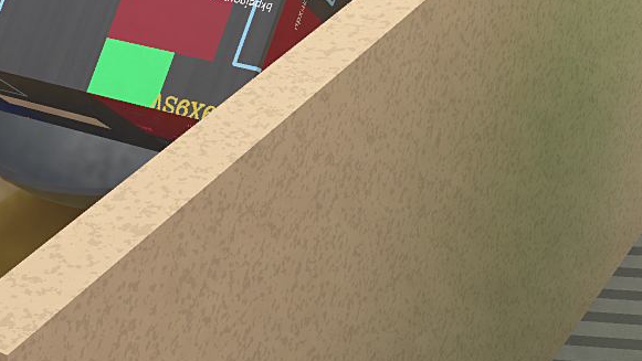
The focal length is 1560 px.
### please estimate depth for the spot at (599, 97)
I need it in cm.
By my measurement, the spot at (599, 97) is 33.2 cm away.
33.2

